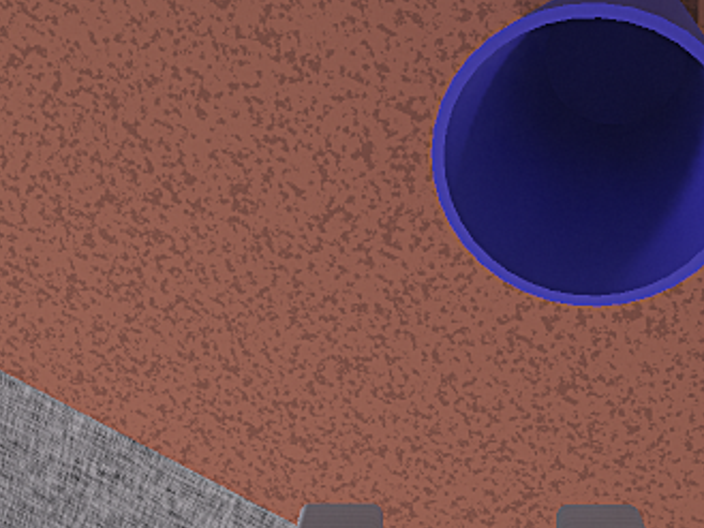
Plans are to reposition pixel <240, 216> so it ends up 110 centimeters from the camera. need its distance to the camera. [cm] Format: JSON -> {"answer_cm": 37}
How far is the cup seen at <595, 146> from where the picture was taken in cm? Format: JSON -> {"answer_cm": 29}
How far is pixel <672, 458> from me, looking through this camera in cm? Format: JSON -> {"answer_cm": 36}
